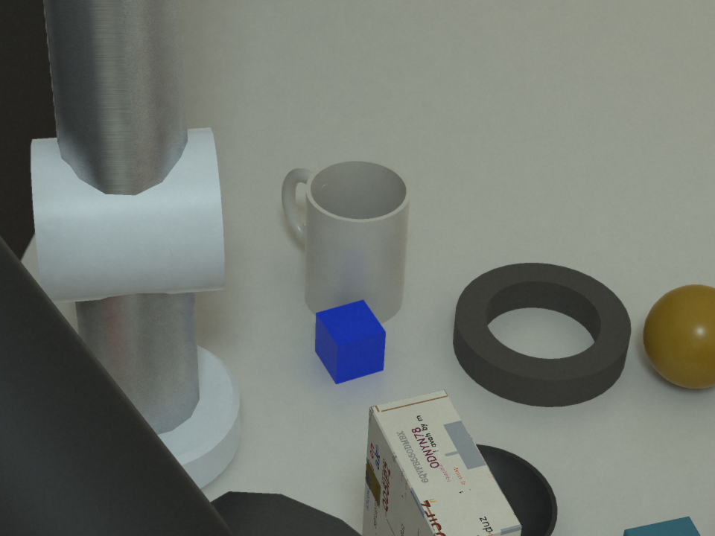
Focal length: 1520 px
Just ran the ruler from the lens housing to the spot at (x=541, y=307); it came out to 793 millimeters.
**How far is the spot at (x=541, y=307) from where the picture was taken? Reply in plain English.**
The camera is separated from the spot at (x=541, y=307) by 793 millimeters.

